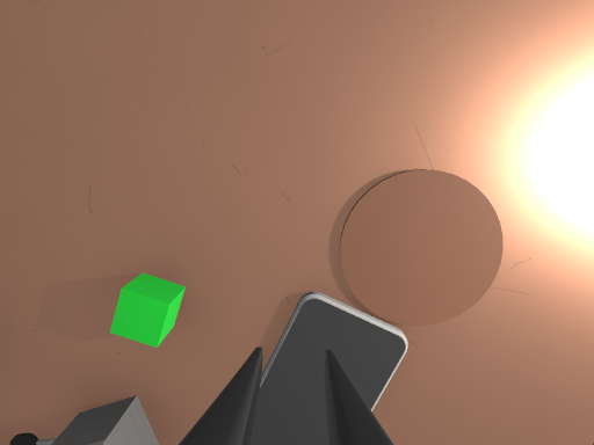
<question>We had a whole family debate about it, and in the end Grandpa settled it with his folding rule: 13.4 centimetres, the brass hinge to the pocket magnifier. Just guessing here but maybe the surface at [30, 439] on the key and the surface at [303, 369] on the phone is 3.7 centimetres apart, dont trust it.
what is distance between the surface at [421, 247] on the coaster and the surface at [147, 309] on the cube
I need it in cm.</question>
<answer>16 centimetres</answer>
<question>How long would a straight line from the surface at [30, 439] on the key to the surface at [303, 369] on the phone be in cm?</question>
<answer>19.3 centimetres</answer>
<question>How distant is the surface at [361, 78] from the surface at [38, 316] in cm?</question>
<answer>24.7 centimetres</answer>
